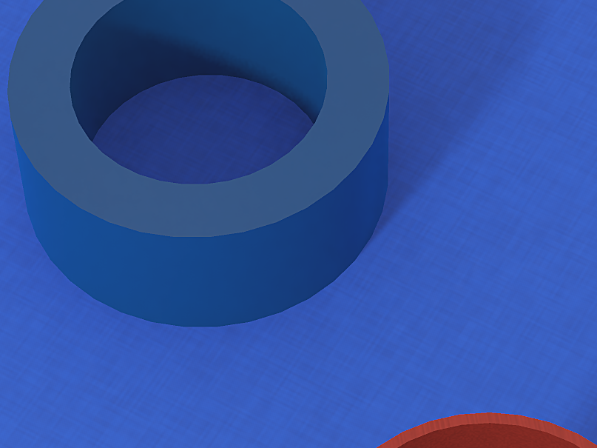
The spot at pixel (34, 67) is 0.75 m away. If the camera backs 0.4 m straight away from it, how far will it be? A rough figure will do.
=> 1.15 m
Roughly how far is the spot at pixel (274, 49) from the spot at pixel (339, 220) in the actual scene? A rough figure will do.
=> 0.07 m
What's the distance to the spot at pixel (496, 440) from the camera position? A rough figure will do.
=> 0.63 m
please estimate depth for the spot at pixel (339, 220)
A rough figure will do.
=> 0.74 m
